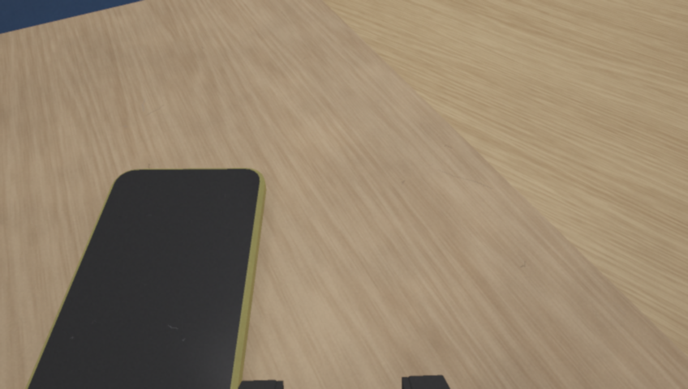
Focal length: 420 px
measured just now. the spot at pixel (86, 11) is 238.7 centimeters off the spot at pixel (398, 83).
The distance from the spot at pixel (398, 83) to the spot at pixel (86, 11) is 238.7 centimeters.
